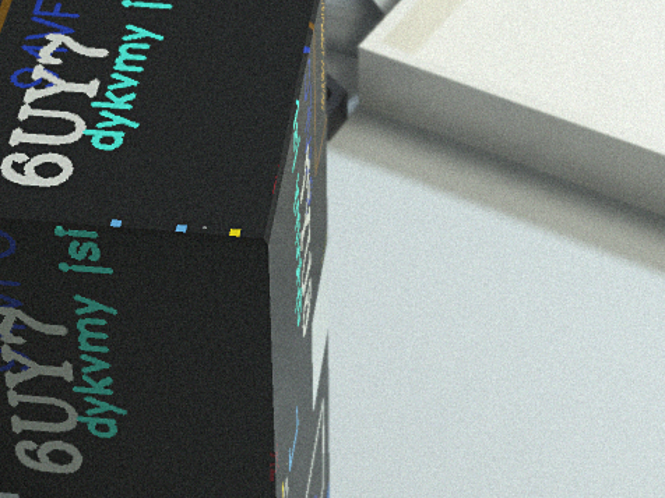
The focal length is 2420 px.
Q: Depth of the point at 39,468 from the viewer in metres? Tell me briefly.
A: That's 0.418 m.
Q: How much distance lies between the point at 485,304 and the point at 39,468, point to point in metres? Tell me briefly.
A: Just about 0.242 m.
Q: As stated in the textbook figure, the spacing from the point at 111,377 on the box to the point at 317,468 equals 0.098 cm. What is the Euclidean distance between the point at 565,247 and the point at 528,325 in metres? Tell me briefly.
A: I'd say 0.033 m.
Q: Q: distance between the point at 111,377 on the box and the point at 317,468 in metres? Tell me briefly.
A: That 0.098 cm doesn't fit this picture. I'd estimate 0.098 m.
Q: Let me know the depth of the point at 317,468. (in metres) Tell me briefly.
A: Estimated at 0.489 m.
